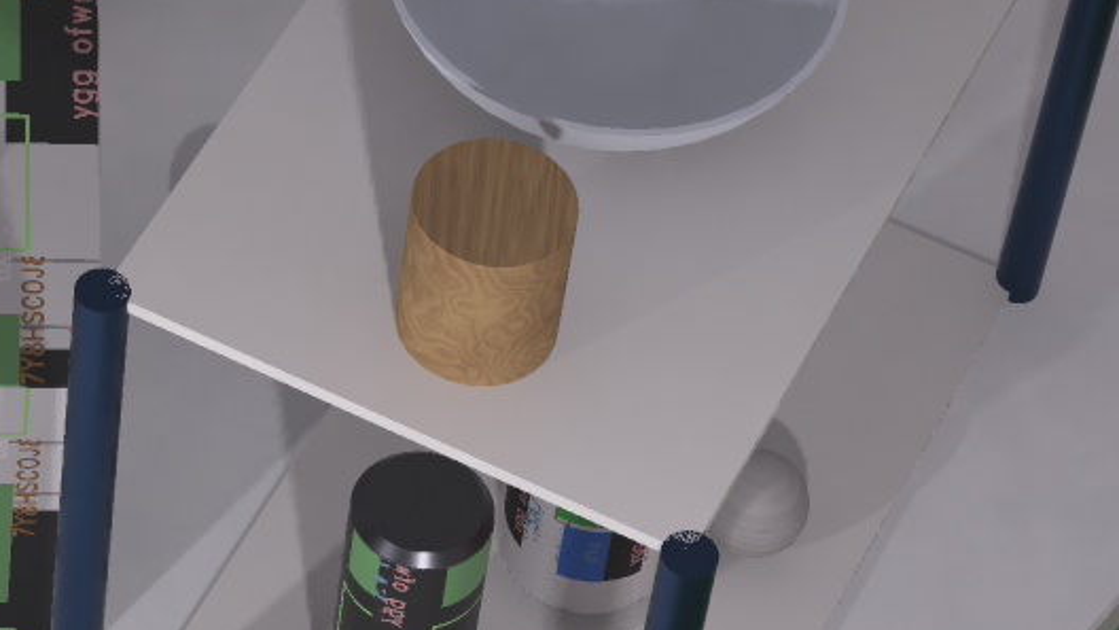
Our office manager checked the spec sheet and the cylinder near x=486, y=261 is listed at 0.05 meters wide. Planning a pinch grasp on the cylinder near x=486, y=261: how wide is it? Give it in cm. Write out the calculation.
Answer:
True span = 5.0 cm (given)
So the width is 5.0 cm.
